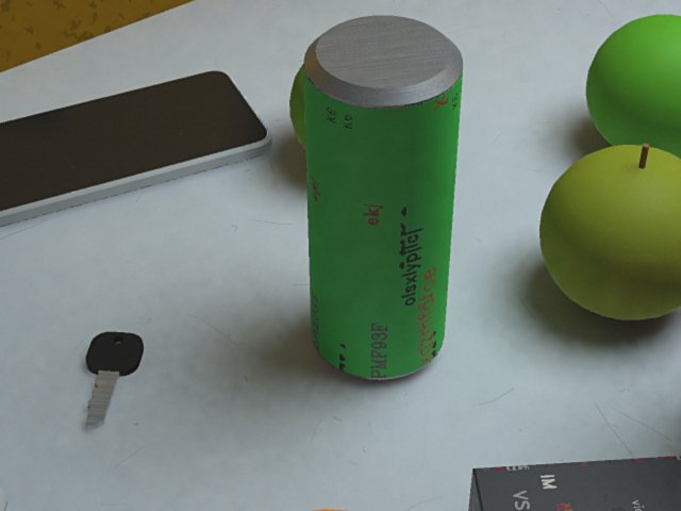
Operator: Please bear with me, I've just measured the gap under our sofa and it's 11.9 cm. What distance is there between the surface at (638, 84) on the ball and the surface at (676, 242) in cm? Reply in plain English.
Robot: I get 10.6 cm.
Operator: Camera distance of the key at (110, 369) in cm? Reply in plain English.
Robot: Approximately 49 cm.
